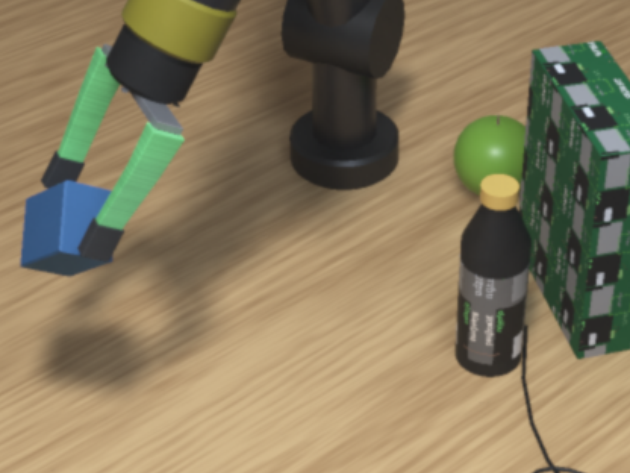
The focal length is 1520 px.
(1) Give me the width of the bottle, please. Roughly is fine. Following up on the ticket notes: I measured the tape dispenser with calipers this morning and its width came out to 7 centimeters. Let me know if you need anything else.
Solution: Just about 5 centimeters.
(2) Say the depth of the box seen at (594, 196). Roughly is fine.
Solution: The camera is 120 centimeters from the box seen at (594, 196).
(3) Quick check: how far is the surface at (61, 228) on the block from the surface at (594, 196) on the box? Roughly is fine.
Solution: About 42 centimeters, straight-line.
